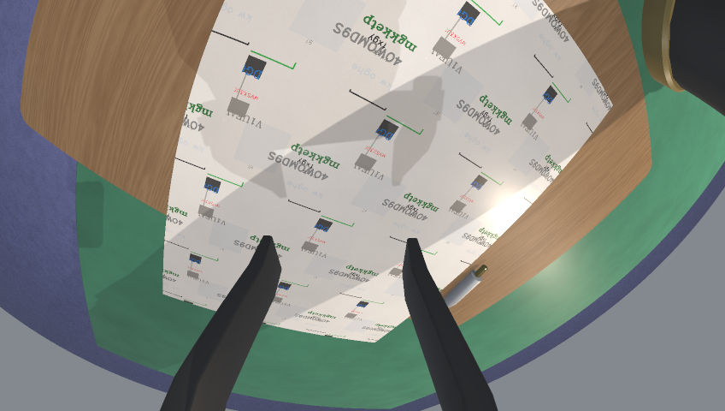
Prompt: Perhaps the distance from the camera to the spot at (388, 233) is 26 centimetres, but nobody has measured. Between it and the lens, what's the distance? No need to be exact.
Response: 18 centimetres

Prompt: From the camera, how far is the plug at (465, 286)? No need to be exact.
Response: 21 centimetres

